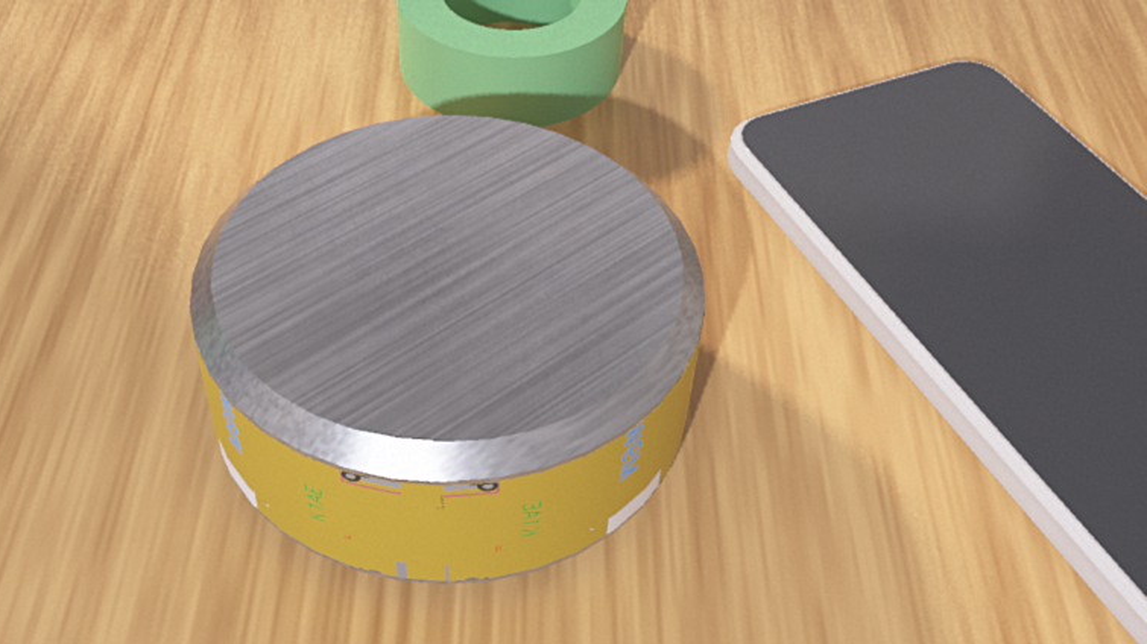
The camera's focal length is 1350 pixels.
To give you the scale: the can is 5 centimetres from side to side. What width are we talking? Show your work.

Real size = 5.0 cm, as given
So the width is 5.0 cm.
